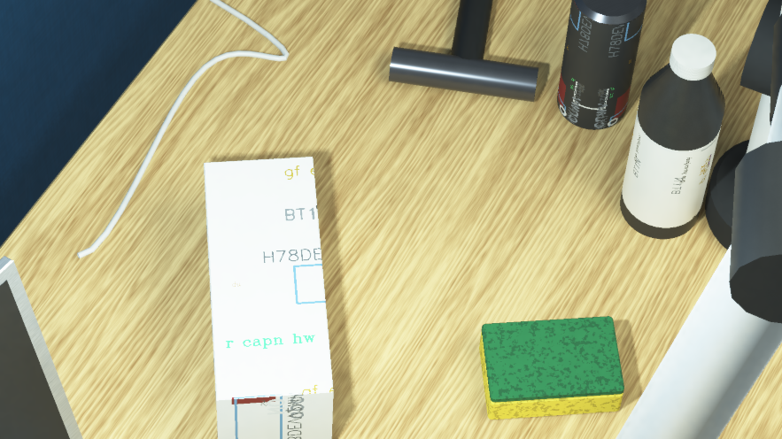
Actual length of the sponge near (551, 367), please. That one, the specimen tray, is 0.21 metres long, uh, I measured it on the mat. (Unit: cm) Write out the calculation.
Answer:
Distance: about 160.8 cm
Edge pixels: (481, 372), (619, 362)
Span in the image = sqrt((619 - 481)^2 + (372 - 362)^2) = 138 px
Focal length: about 2370 px
True span = distance * span in the image / focal length = 160.8 * 138 / 2370 = 9.4 cm
